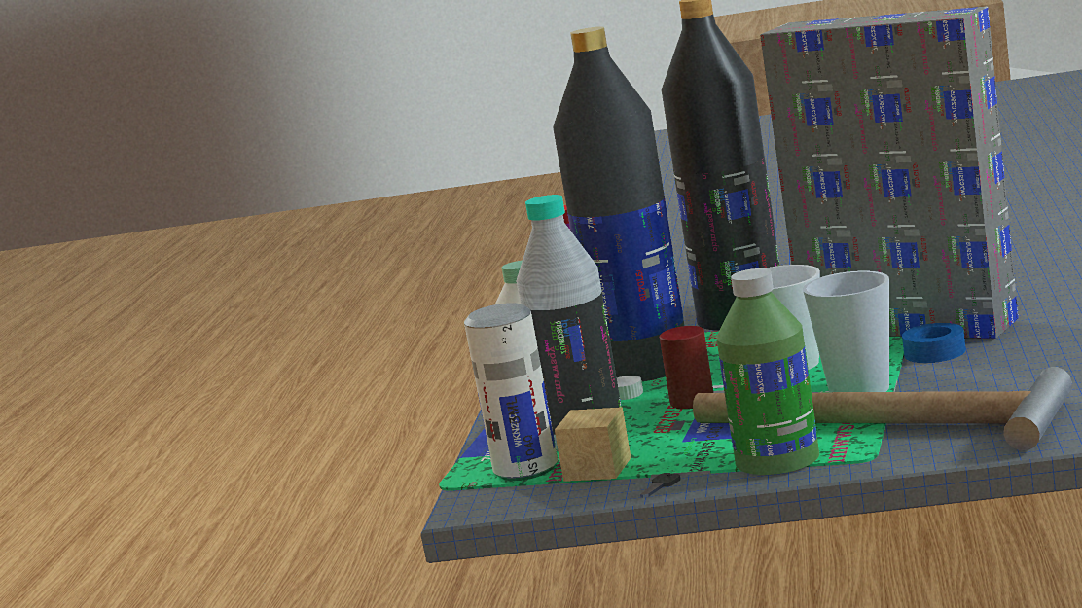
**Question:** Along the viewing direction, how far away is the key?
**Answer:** 4.6 feet.

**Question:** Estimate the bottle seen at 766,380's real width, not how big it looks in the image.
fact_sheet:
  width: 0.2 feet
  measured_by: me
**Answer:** 0.2 feet.

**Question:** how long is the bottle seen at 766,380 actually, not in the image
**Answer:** 0.5 feet.

